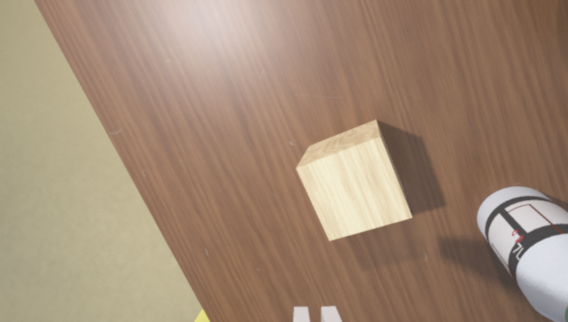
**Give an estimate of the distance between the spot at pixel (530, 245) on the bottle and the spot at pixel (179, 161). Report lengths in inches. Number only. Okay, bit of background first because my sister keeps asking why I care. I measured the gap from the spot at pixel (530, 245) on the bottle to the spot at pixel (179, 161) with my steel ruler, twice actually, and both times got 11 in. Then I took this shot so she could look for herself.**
11

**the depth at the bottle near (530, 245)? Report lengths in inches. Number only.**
7.3

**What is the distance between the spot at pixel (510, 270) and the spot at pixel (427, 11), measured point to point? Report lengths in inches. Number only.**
7.1

